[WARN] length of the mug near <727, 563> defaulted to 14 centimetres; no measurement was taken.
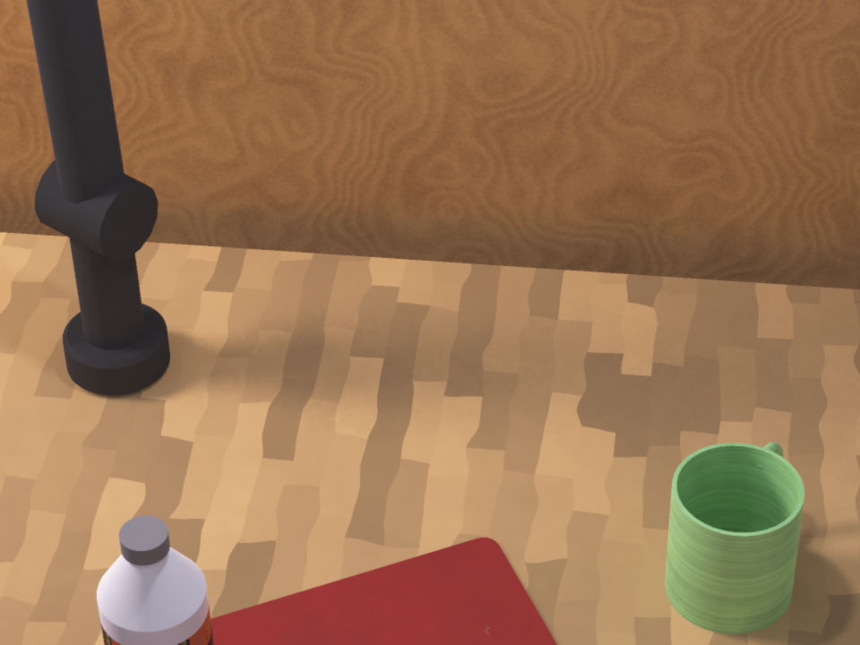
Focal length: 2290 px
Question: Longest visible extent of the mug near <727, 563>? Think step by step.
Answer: Distance from the camera ≈ 155.1 cm
Edges: (727, 633), (741, 443)
Span in the image = √((741 - 727)² + (633 - 443)²) = 191 px
True span = distance from the camera × span in the image / focal length = 155.1 × 191 / 2290 = 12.9 cm
